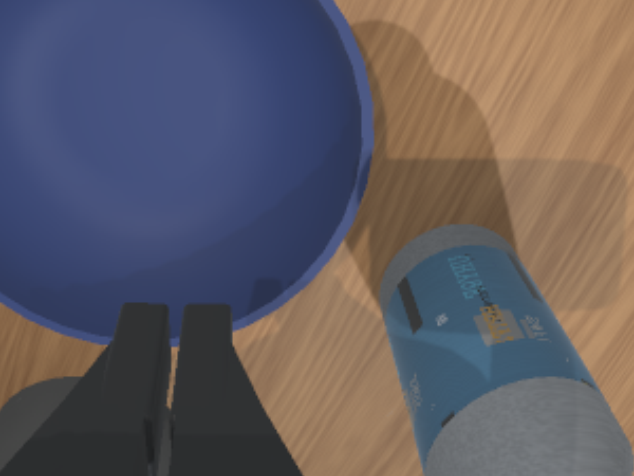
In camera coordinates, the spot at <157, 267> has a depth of 9 inches.
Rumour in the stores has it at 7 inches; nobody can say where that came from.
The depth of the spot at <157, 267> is 9 inches.
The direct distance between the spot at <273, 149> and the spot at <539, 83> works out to 3 inches.
